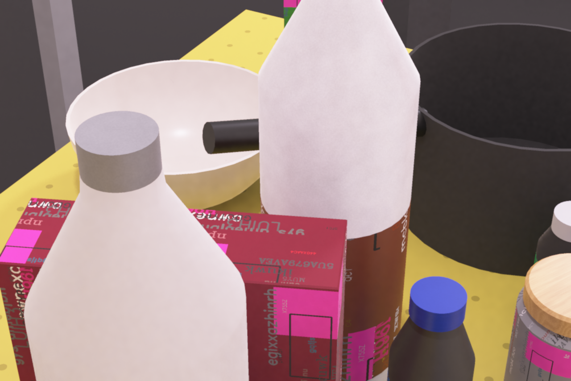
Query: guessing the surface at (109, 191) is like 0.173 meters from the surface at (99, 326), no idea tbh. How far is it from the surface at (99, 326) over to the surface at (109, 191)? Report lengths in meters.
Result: 0.051
